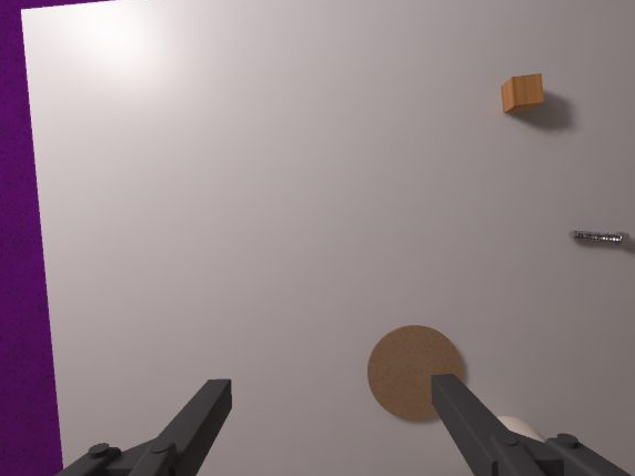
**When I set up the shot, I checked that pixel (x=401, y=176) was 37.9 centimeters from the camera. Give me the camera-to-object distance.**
37.9 centimeters

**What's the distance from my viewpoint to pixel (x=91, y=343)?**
40.4 centimeters

